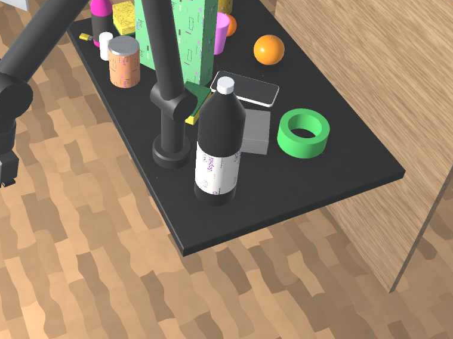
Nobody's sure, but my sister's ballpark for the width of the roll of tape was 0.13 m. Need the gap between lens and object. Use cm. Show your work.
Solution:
Physical size ~ 10.7 cm
Edge pixels: (279, 127), (326, 139)
Size in the image = sqrt((326 - 279)**2 + (139 - 127)**2) = 49 px
Focal length ~ 680 px
Depth = focal length * physical size / size in the image = 680 * 10.7 / 49 = 148.5 cm
